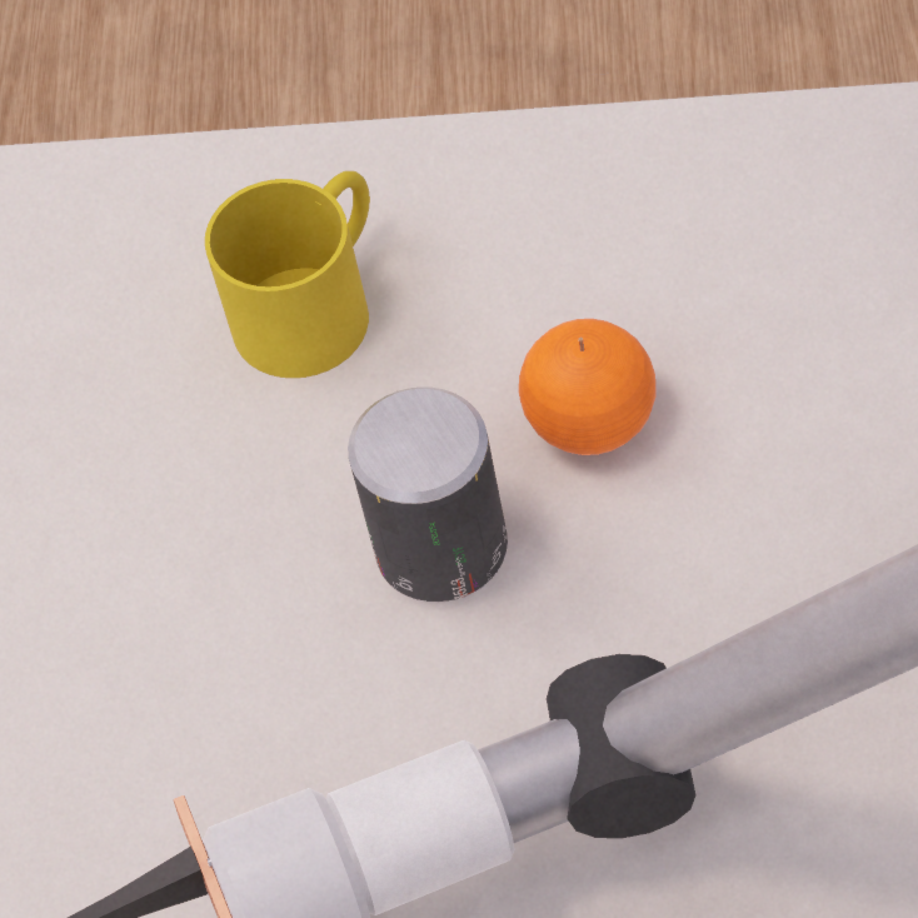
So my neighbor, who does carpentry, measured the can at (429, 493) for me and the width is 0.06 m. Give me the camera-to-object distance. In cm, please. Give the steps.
Physical span ≈ 6.0 cm (as stated)
Edges: (363, 511), (495, 478)
Apparent span = √((495 - 363)² + (511 - 478)²) = 136 px
Focal length ≈ 2890 px
Depth = focal length × physical span / apparent span = 2890 × 6.0 / 136 = 127.5 cm
